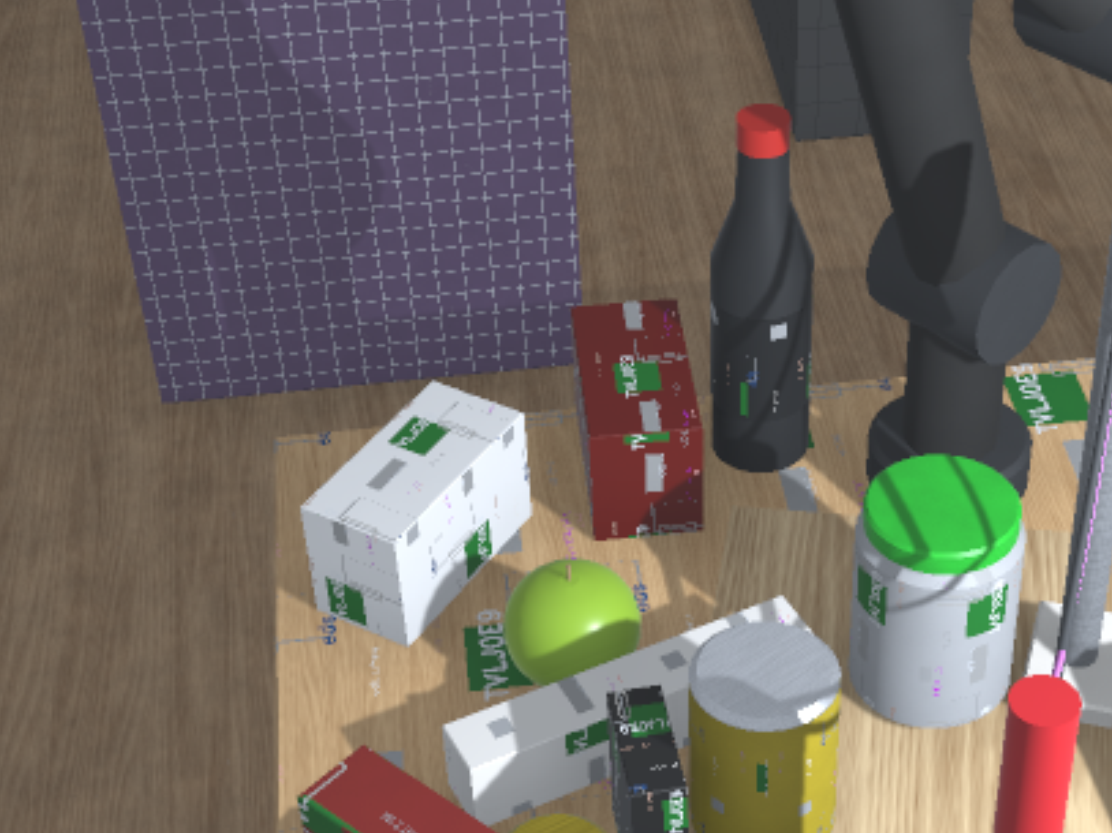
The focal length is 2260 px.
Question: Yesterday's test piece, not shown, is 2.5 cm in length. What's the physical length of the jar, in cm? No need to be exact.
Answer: Around 14 cm.

